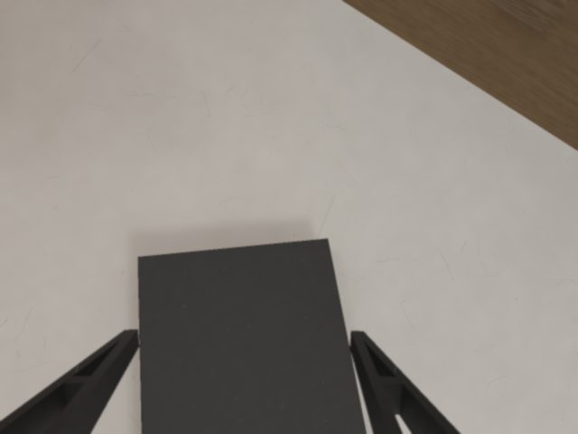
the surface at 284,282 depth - 23.2 centimeters.
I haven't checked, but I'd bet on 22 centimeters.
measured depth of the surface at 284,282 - 23.2 centimeters.
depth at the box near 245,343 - 21.5 centimeters.
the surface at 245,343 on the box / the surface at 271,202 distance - 10.1 centimeters.
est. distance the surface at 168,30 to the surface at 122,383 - 26.5 centimeters.
